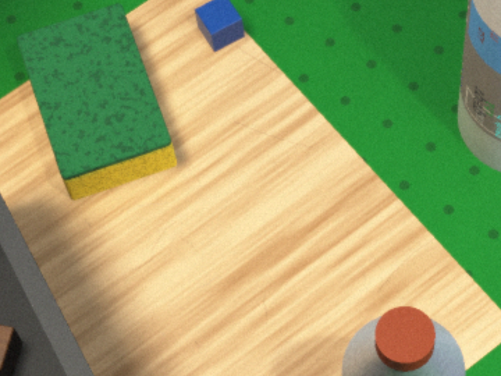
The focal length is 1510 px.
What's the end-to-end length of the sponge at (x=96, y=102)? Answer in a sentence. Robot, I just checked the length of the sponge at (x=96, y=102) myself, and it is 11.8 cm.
Along its longest axis, the sponge at (x=96, y=102) measures 11.8 cm.
